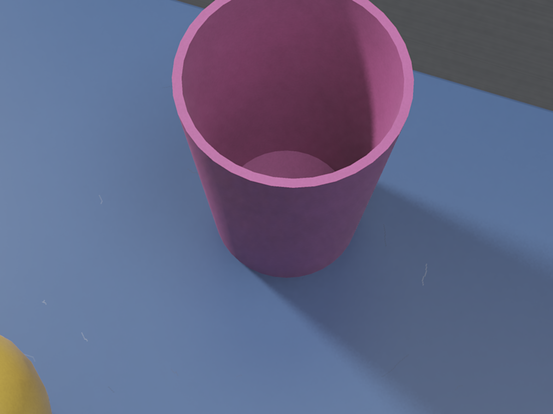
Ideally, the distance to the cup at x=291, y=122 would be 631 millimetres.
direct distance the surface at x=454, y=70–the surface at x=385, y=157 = 447 millimetres
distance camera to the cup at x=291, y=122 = 571 millimetres
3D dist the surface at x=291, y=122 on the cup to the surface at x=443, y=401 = 116 millimetres
